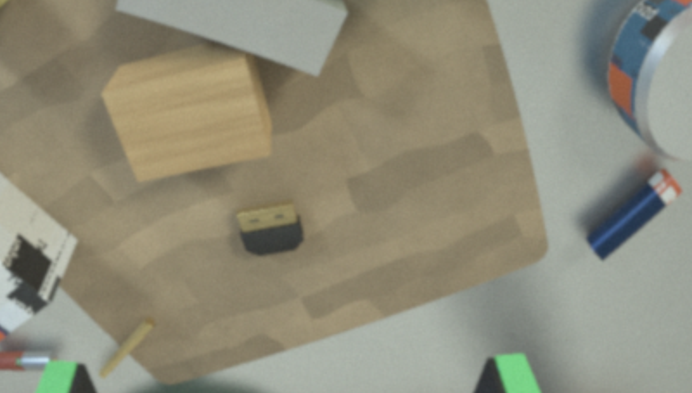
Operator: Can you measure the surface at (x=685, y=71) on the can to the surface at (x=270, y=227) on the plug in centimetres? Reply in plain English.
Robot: Straight-line distance, the surface at (x=685, y=71) on the can to the surface at (x=270, y=227) on the plug: 21.7 centimetres.
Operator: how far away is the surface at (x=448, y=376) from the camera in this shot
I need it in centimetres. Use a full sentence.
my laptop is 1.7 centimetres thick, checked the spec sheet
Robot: The surface at (x=448, y=376) sits 38.1 centimetres from the camera.
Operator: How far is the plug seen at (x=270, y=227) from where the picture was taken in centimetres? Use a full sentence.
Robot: Measured from the camera, the plug seen at (x=270, y=227) is 27.4 centimetres away.
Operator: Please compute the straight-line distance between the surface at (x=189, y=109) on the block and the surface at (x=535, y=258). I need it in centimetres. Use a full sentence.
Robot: Taking depth into account, the surface at (x=189, y=109) on the block and the surface at (x=535, y=258) are 22 centimetres apart.
